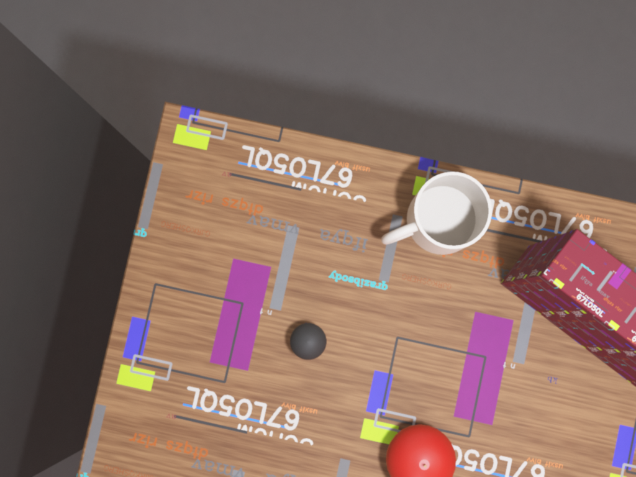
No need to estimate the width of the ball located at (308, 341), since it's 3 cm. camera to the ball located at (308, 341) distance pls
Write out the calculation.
Real size ≈ 3.0 cm (from the question)
Edge pixels: (290, 341), (326, 341)
Apparent size = 326 − 290 = 36 px
Focal length ≈ 970 px
Distance = focal length × real size / apparent size = 970 × 3.0 / 36 = 80.8 cm
